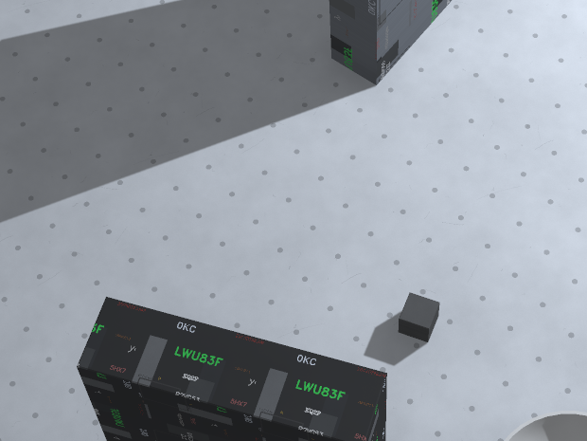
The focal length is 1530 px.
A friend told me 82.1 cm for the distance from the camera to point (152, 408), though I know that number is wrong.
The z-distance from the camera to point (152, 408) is 105 cm.
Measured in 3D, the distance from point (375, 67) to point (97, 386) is 54.8 cm.
